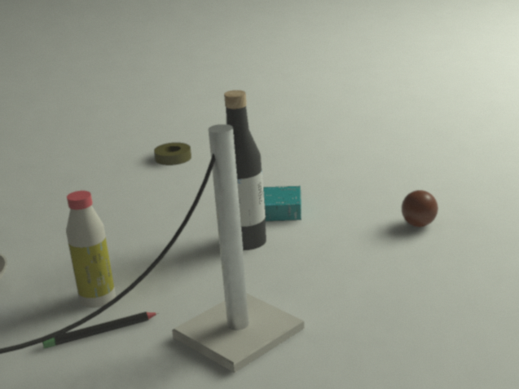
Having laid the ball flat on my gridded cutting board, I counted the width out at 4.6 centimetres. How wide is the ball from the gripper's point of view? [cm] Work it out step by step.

Real size ≈ 4.6 cm, as given
So the width is 4.6 cm.
